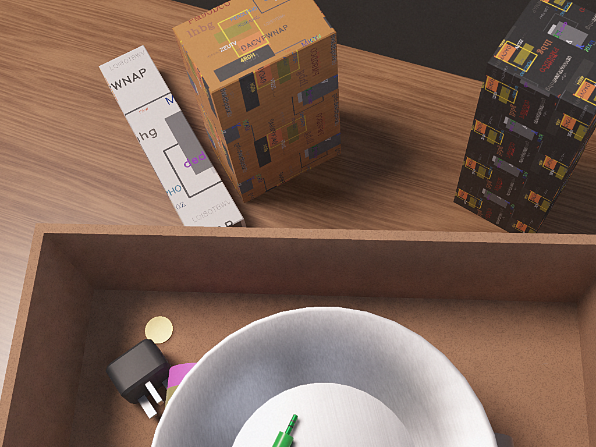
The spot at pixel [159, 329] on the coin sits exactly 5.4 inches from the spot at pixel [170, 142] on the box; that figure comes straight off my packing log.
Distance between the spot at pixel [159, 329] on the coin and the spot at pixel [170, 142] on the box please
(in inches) 5.4
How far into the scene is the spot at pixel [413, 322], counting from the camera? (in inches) 22.1
